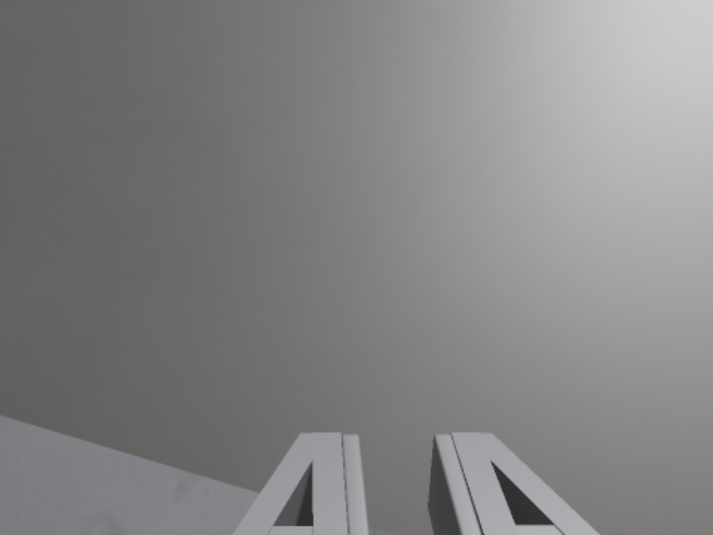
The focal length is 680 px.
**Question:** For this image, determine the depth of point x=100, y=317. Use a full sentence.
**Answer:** In camera coordinates, point x=100, y=317 has a depth of 0.129 meters.

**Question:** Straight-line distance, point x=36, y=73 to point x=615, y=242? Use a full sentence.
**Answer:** The direct distance between point x=36, y=73 and point x=615, y=242 works out to 0.144 meters.

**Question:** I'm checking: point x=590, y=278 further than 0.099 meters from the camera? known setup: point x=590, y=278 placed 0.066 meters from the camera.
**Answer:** no

